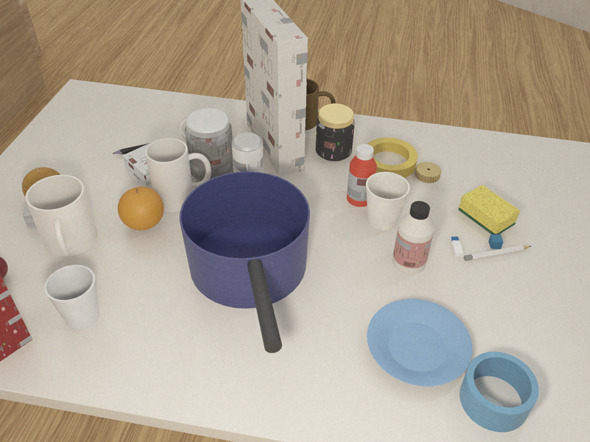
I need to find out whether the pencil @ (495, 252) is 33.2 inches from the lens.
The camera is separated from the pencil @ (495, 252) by 39.9 inches.
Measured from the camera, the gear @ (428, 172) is 45.6 inches away.
